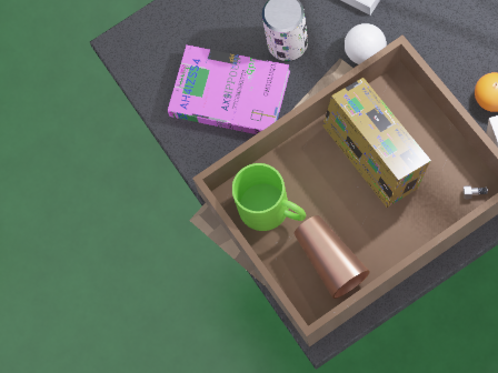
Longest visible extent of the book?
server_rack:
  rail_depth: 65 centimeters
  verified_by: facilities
17 centimeters
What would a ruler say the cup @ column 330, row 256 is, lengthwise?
13 centimeters
